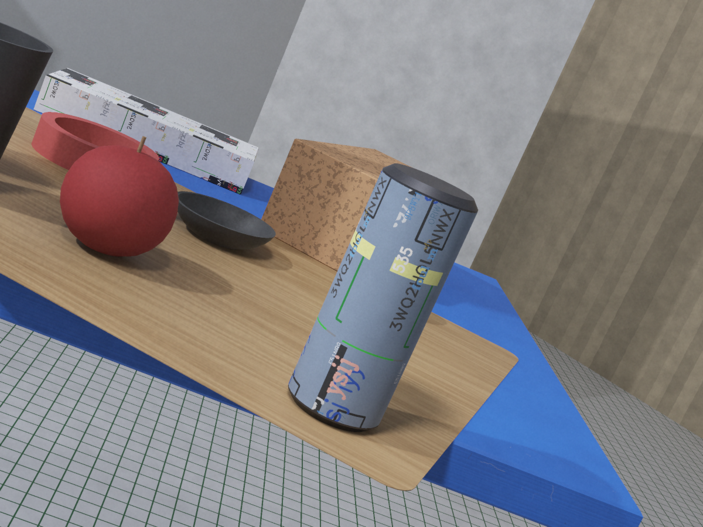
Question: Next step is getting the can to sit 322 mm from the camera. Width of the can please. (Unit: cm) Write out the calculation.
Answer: Distance from the camera ≈ 55.1 cm
Edges: (334, 279), (426, 320)
Span in the image = sqrt((426 - 334)^2 + (320 - 279)^2) = 101 px
Focal length ≈ 1080 px
Actual span = distance from the camera * span in the image / focal length = 55.1 * 101 / 1080 = 5.2 cm
